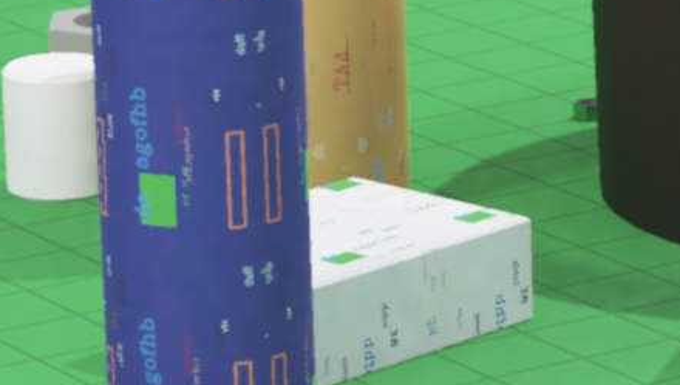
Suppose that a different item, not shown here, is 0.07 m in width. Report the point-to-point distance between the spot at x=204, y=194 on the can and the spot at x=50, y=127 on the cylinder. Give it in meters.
0.27

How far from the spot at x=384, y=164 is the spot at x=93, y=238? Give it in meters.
0.09

